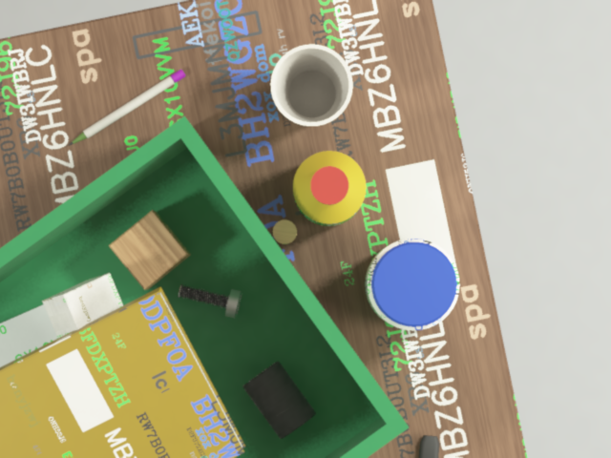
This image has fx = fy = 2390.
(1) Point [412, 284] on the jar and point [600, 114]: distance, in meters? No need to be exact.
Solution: 1 m
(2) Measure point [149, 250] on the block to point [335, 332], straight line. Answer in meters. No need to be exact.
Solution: 0.2 m
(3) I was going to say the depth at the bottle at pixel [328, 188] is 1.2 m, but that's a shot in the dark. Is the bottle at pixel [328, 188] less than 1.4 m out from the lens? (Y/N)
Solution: N
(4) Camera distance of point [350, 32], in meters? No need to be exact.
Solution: 2 m
